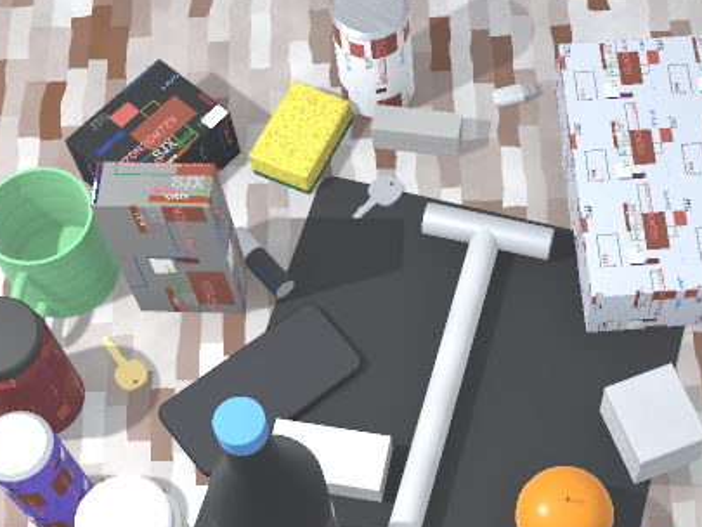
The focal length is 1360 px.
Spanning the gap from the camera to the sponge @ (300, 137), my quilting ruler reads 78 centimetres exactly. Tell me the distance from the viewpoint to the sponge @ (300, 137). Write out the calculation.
Depth: about 78.0 cm, as given
Answer: 78.0 cm
